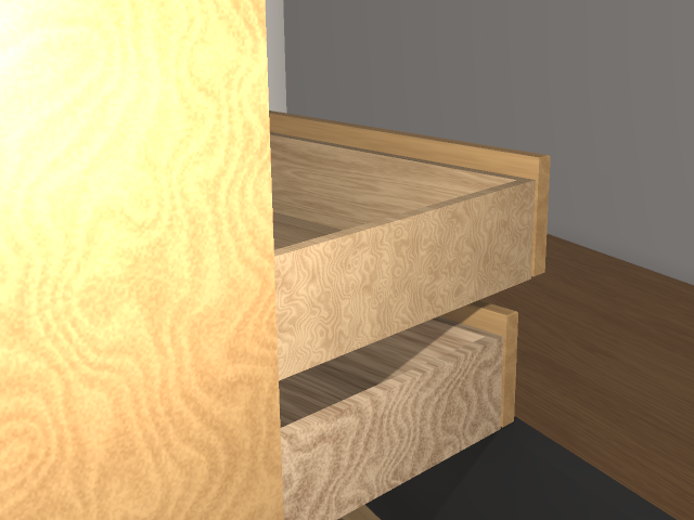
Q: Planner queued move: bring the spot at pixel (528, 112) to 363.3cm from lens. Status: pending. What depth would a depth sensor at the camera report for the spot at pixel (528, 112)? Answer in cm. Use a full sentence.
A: Measured from the camera, the spot at pixel (528, 112) is 400.4cm away.
